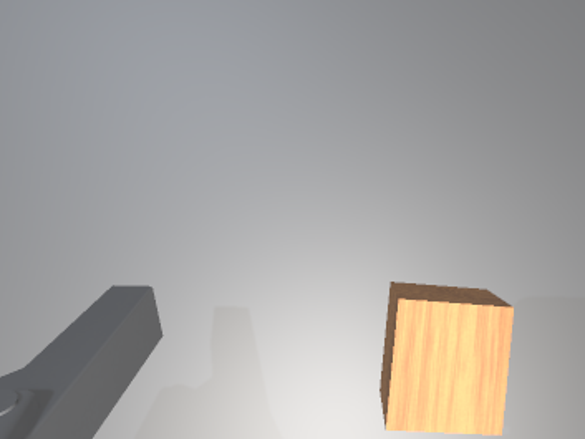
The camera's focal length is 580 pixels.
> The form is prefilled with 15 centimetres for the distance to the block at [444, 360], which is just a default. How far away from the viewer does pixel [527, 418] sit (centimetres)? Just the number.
15
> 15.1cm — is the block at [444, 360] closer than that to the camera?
Yes.
